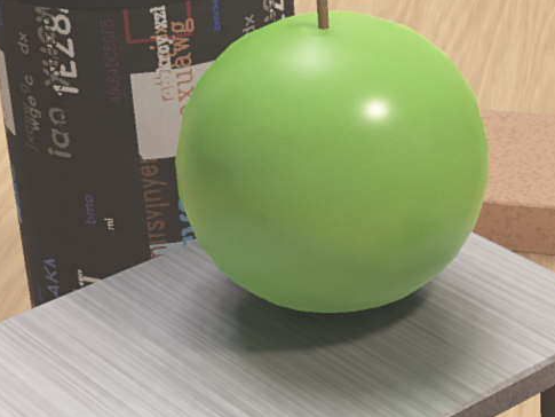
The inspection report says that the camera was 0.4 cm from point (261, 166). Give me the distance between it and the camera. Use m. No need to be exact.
It looks closer to 0.4 m, so I'd double-check that 0.4 cm.
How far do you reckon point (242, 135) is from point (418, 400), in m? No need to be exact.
~0.07 m
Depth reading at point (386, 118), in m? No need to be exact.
~0.4 m
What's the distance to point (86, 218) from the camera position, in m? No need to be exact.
~0.54 m
